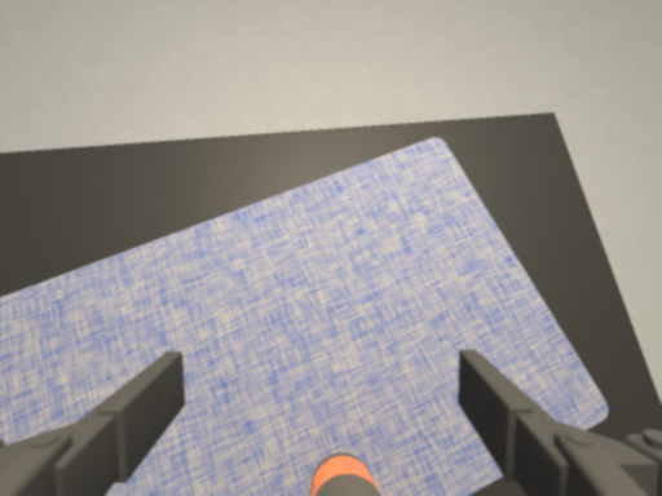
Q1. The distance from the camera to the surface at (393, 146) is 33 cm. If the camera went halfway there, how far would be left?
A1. It works out to 16.5 cm.

